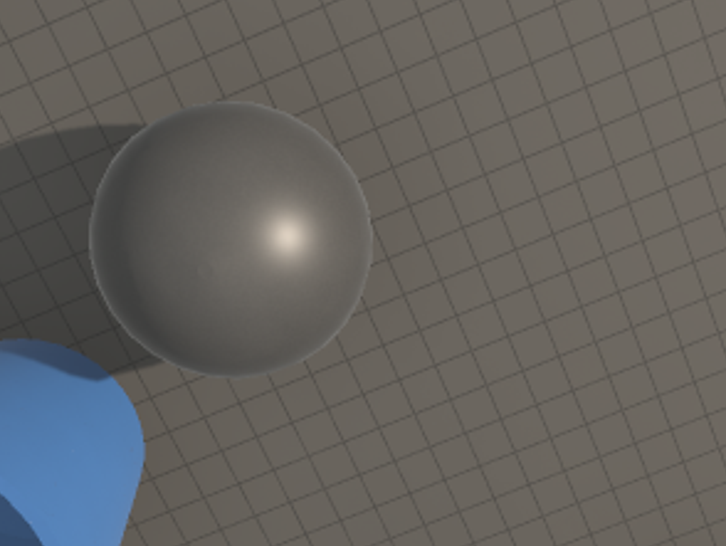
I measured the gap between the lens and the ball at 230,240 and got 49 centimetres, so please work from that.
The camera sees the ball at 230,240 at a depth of 49 centimetres.
